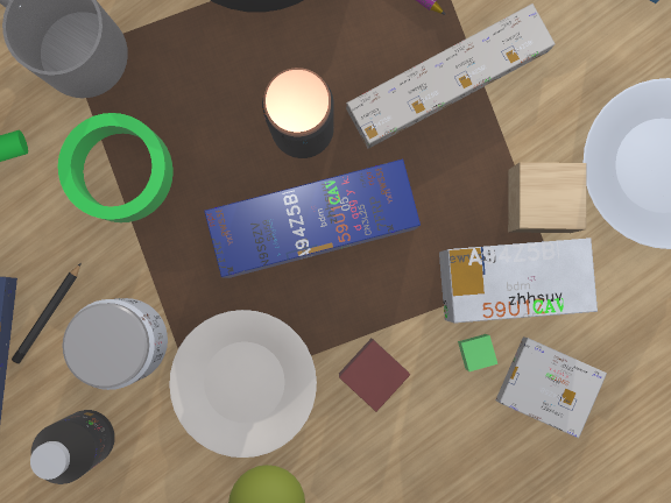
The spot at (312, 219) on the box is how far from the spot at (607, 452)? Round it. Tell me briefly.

Somewhere around 37 cm.

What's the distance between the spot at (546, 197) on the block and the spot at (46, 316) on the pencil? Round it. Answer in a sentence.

My estimate is 49 cm.

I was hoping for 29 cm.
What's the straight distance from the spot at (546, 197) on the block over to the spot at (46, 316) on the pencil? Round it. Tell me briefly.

49 cm or so.

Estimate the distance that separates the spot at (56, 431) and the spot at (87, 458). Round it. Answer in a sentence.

They're about 4 cm apart.

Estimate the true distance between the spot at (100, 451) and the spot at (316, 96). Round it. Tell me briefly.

Straight line: 38 cm.

